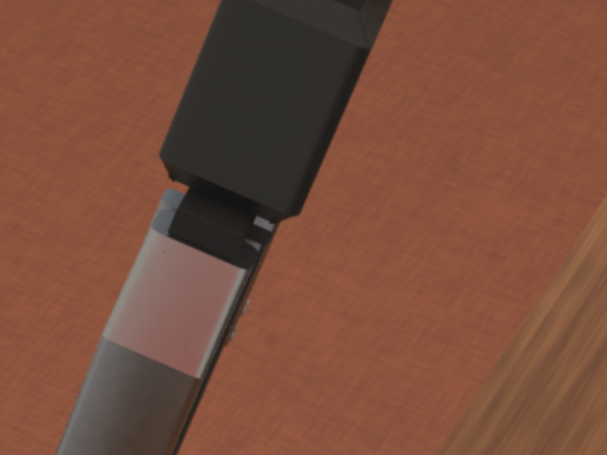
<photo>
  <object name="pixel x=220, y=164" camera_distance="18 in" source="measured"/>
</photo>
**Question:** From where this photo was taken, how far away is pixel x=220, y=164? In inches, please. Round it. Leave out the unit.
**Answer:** 18

